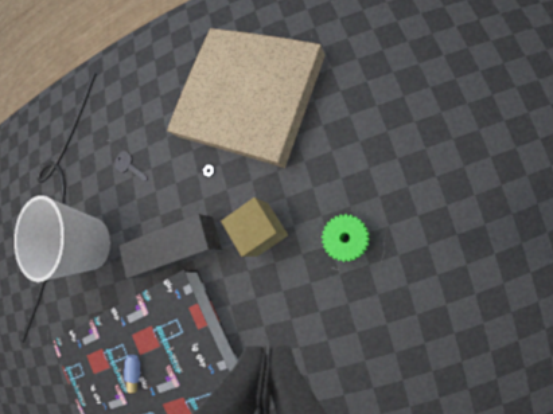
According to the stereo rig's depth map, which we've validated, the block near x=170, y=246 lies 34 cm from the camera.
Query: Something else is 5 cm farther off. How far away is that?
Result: Going by the figure you gave, it's 39 cm.
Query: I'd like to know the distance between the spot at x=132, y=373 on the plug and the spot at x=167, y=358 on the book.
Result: It comes to 3.9 cm.
